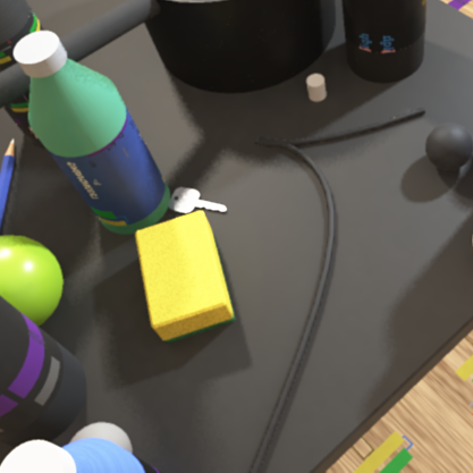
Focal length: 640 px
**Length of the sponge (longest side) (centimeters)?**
Around 9.2 cm

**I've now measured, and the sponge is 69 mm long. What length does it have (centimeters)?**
6.9 cm

